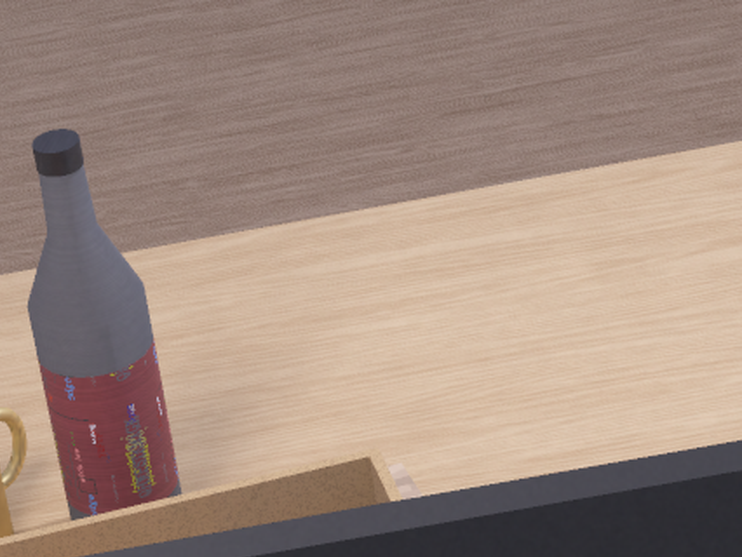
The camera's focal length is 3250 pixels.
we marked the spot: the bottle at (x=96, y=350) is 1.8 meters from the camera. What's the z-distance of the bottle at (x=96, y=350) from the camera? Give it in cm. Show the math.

Distance from the camera ≈ 180.0 cm (from the question)
Answer: 180.0 cm
